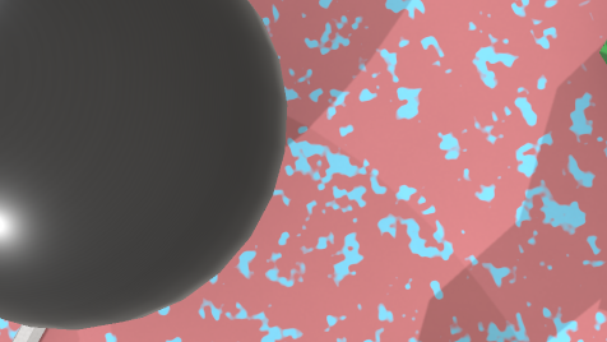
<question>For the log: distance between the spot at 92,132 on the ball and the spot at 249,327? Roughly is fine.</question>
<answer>3 inches</answer>
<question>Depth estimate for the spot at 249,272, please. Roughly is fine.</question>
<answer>6 inches</answer>
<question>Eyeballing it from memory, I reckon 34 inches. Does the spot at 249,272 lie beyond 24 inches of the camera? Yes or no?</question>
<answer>no</answer>
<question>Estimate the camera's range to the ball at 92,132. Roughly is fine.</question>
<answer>4 inches</answer>
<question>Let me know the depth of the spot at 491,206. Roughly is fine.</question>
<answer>6 inches</answer>
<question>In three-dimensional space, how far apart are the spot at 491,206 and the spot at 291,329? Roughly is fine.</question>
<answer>2 inches</answer>
